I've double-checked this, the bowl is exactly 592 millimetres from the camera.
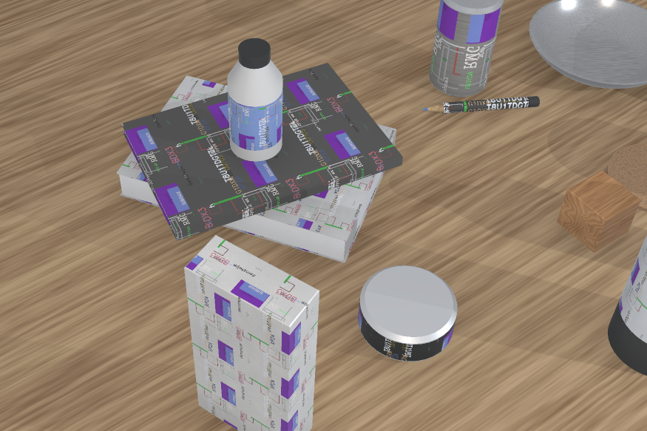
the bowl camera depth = 592 millimetres
